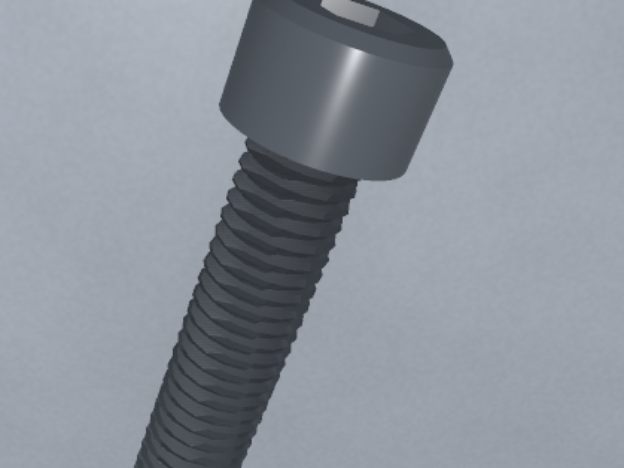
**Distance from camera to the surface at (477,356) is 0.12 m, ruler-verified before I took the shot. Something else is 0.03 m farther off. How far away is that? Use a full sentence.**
It works out to 0.15 m.

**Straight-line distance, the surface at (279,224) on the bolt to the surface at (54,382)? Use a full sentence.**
In the real scene, the surface at (279,224) on the bolt and the surface at (54,382) are separated by 0.047 m, point to point.

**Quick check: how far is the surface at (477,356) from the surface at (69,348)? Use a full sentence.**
The surface at (477,356) and the surface at (69,348) are 0.056 m apart.

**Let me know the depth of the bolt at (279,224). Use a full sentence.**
The bolt at (279,224) has a depth from the camera of 0.09 m.

